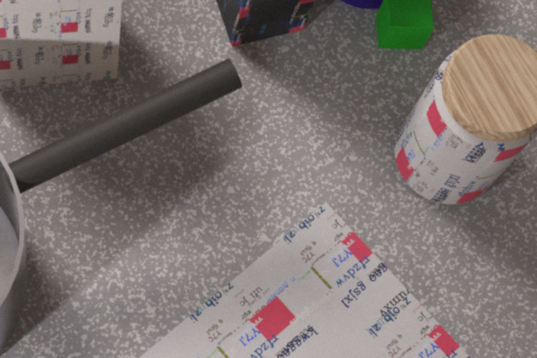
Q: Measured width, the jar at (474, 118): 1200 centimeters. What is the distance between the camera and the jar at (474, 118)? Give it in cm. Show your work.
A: 1200 centimeters can't be right, so I'll go by the picture.
Actual size ≈ 8.2 cm
Edges: (431, 80), (515, 157)
Size in pixels = √((515 − 431)² + (157 − 80)²) = 114 px
Focal length ≈ 1200 px
Depth = focal length × actual size / size in pixels = 1200 × 8.2 / 114 = 86.3 cm
